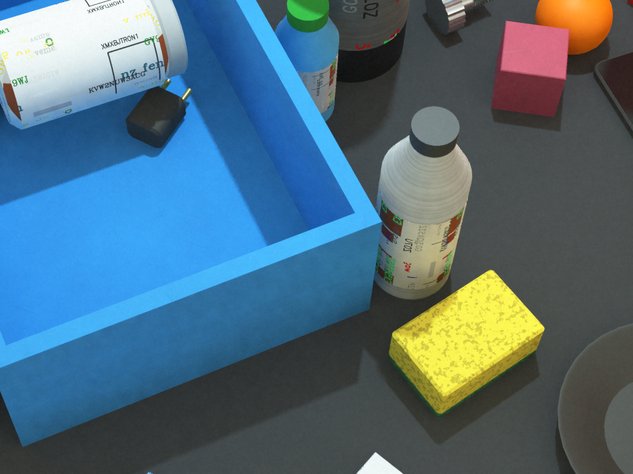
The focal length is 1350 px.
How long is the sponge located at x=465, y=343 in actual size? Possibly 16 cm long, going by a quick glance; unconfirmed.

9.6 cm.

